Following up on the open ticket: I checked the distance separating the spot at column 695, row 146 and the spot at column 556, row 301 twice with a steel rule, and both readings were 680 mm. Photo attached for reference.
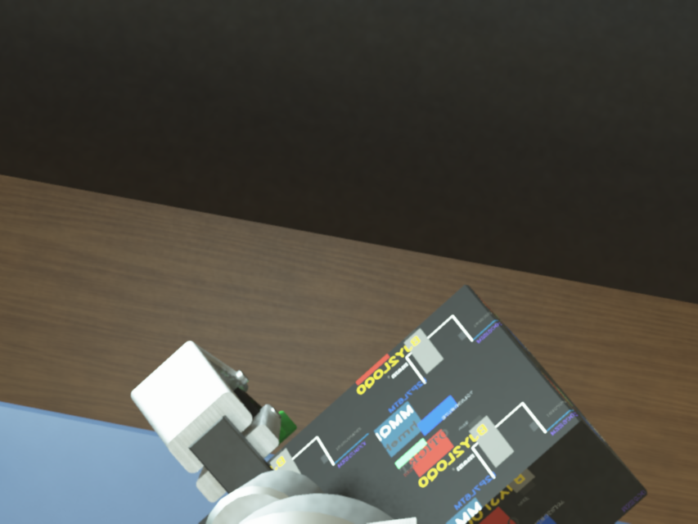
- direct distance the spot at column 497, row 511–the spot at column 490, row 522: 4 mm
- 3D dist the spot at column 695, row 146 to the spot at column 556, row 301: 680 mm
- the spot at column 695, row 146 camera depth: 1081 mm
